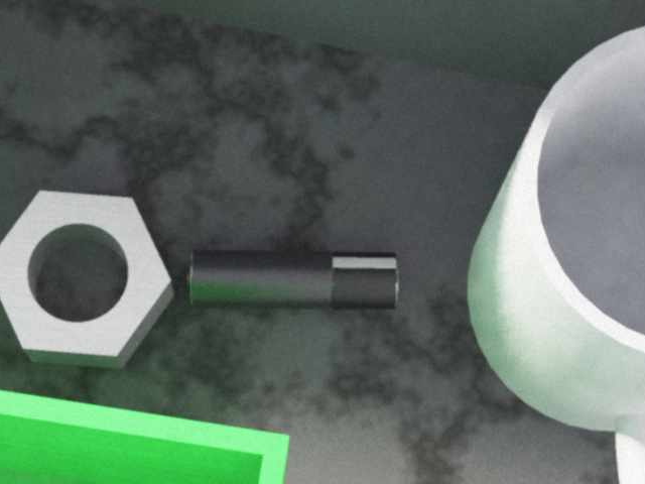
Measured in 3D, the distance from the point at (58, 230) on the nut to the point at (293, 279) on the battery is 6 cm.
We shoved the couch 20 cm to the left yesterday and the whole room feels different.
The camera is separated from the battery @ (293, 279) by 51 cm.
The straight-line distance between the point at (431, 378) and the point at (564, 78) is 12 cm.
